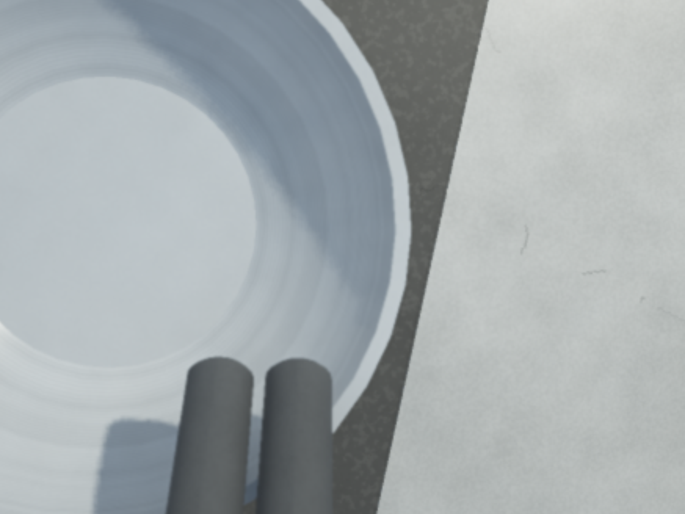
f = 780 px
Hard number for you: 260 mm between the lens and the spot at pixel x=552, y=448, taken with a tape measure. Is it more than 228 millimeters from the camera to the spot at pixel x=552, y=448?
Yes.
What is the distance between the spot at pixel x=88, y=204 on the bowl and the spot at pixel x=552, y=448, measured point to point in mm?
168
